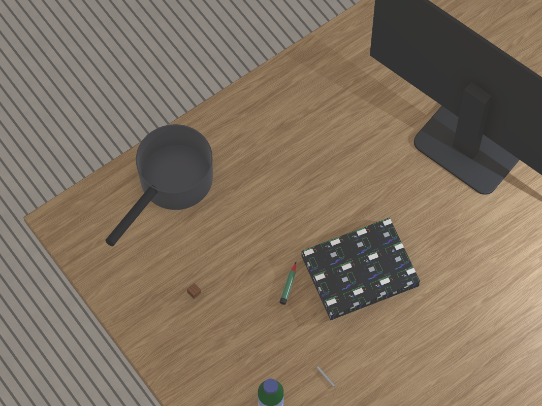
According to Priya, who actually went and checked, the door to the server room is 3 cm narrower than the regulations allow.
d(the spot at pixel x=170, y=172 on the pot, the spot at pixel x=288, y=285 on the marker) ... 39 cm
